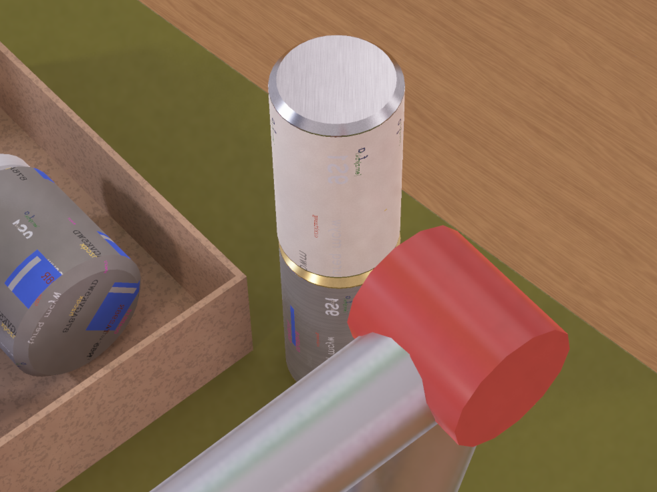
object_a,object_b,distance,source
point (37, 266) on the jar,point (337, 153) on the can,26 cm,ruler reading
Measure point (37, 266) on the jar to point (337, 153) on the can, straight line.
As the crow flies, point (37, 266) on the jar to point (337, 153) on the can is 26 cm.
